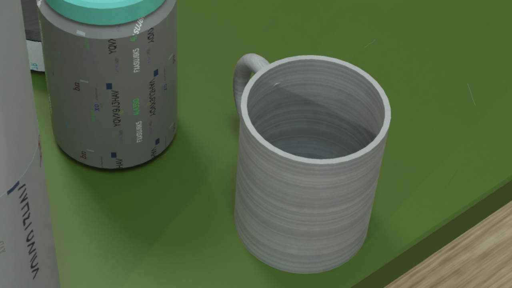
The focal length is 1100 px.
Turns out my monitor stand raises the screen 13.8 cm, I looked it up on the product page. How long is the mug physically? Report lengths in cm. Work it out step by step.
Depth ≈ 59.8 cm
Endpoints: (306, 273), (313, 55)
Span in pixels = √((313 − 306)² + (273 − 55)²) = 218 px
Actual span = depth × span in pixels / focal length = 59.8 × 218 / 1100 = 11.9 cm
